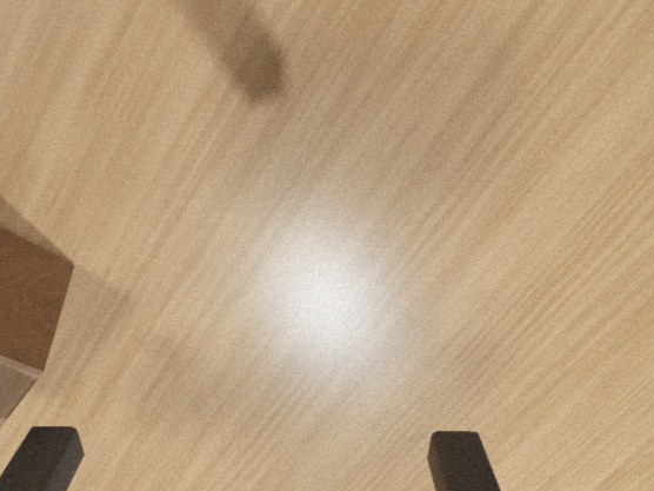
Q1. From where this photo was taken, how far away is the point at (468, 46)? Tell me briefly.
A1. I'd estimate 133 millimetres.

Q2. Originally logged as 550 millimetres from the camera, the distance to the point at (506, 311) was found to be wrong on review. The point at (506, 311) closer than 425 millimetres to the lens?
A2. Yes

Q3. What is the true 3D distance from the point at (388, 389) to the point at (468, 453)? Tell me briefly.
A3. Looks like 95 millimetres.

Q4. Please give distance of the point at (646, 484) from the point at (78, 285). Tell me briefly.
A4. I get 309 millimetres.

